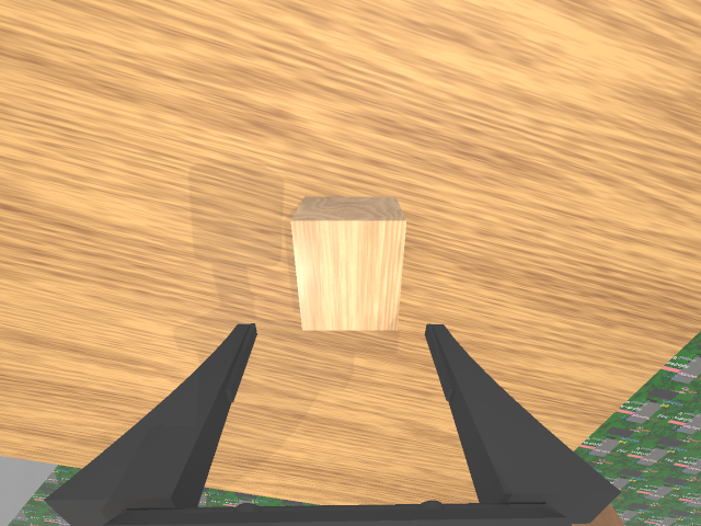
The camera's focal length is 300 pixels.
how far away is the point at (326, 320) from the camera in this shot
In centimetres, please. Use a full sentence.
The range from the camera to the point at (326, 320) is 14.9 cm.
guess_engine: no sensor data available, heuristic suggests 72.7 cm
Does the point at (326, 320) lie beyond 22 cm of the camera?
no
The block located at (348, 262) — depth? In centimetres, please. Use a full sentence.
The depth of the block located at (348, 262) is 13.3 cm.
